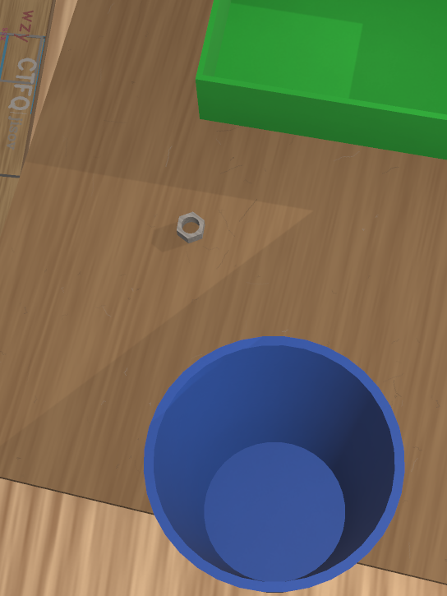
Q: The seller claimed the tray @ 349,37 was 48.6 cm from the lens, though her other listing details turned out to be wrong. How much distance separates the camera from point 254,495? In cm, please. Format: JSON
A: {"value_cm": 52.1}
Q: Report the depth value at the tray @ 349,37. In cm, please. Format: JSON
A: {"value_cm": 58.3}
